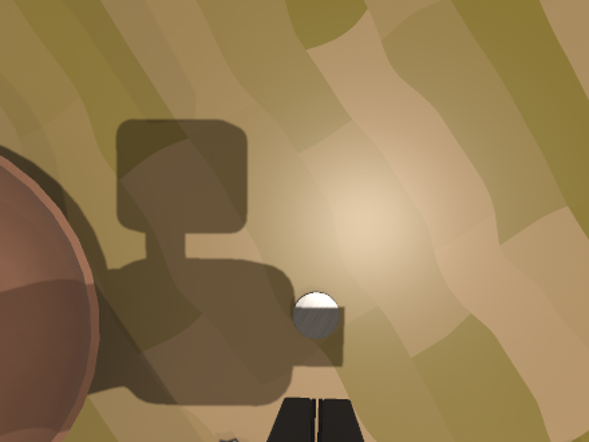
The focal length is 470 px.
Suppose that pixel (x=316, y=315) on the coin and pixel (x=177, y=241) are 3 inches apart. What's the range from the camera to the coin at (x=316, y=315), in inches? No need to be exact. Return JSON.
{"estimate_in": 9}
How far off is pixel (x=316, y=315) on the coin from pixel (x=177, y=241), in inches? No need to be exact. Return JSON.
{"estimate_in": 3}
